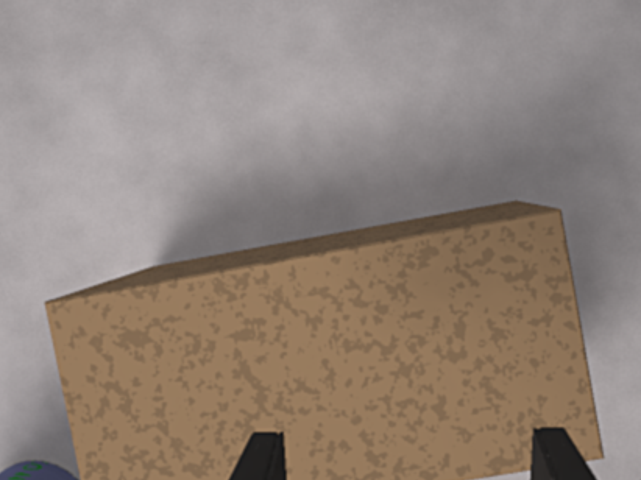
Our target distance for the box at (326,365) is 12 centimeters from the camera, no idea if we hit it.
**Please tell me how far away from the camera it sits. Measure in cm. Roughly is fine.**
Approximately 21 centimeters.

